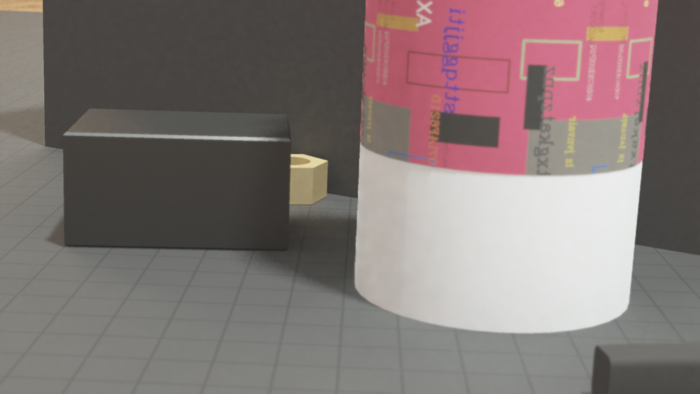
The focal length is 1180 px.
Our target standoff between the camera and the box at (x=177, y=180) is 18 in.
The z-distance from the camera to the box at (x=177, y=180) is 13.8 in.
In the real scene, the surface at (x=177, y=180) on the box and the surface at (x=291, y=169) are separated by 2.9 in, point to point.
